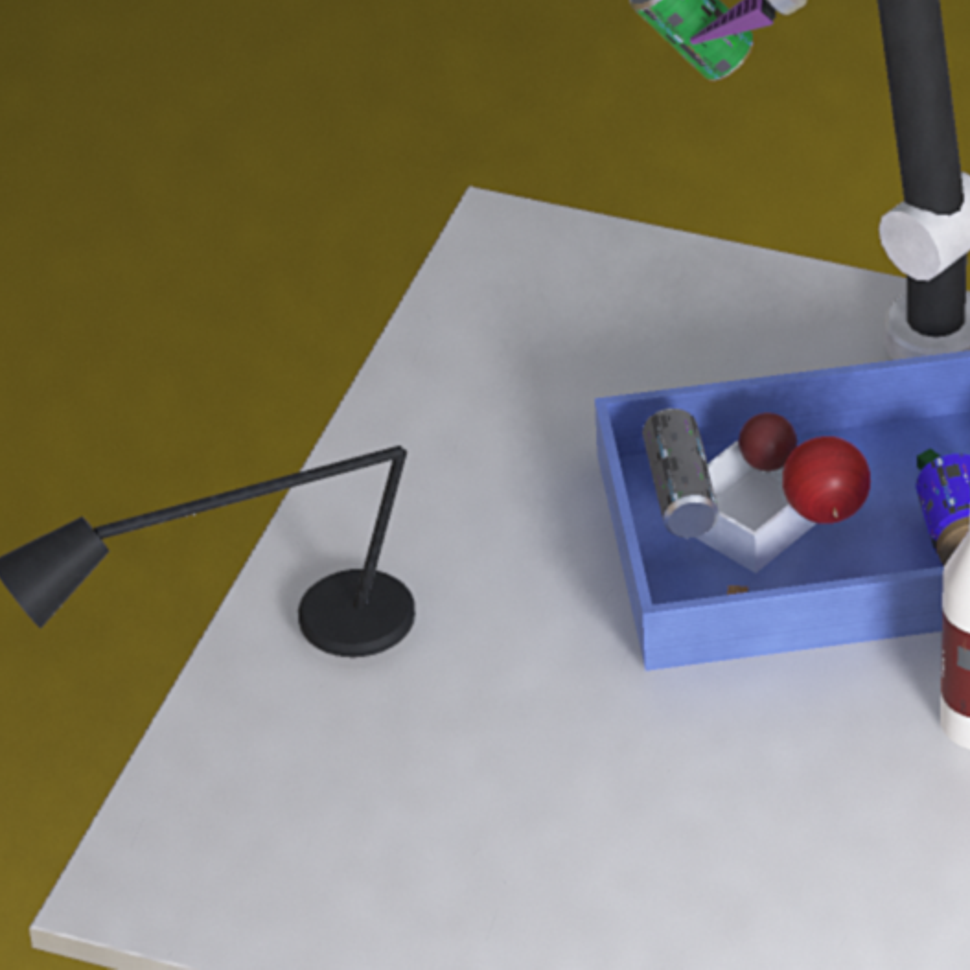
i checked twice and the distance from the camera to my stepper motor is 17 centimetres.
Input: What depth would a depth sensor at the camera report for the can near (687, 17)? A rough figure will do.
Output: 470 centimetres
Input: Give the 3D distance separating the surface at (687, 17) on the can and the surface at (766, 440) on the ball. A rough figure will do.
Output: 47 centimetres
